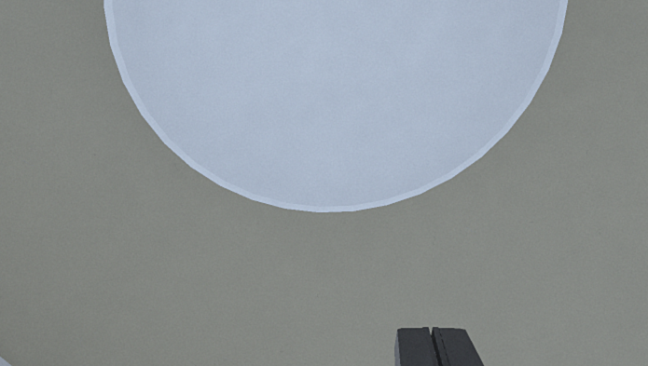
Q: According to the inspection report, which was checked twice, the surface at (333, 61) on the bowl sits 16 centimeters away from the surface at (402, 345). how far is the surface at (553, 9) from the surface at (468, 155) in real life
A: 5.4 centimeters.
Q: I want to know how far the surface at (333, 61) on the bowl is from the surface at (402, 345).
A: 16 centimeters.
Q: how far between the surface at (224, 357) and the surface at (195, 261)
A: 5.7 centimeters.
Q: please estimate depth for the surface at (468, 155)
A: 23.2 centimeters.
